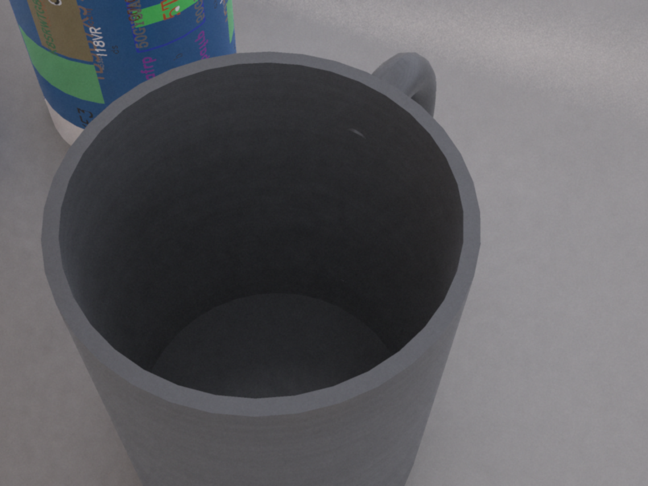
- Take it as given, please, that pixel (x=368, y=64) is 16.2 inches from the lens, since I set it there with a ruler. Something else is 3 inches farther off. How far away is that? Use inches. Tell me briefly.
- It works out to 19.2 inches.
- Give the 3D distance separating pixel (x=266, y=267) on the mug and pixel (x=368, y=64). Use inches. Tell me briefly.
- Pixel (x=266, y=267) on the mug and pixel (x=368, y=64) are 5.2 inches apart.
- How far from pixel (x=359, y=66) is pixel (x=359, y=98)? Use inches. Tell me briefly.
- As the crow flies, pixel (x=359, y=98) to pixel (x=359, y=66) is 7 inches.
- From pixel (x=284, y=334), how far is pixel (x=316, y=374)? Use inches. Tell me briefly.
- As the crow flies, pixel (x=284, y=334) to pixel (x=316, y=374) is 0.8 inches.
